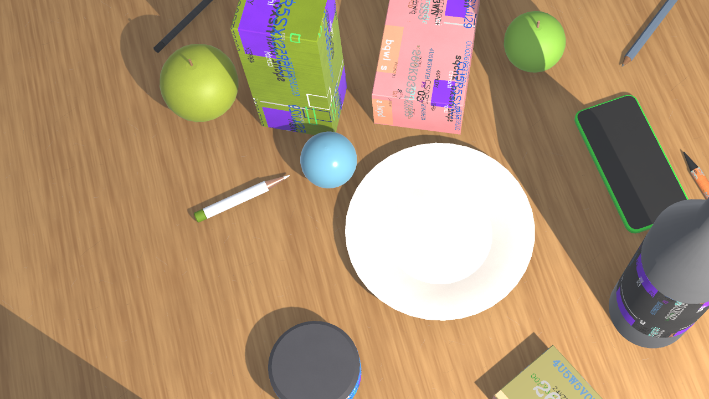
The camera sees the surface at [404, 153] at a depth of 101 cm.
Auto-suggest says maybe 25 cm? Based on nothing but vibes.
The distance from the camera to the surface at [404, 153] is 101 cm.
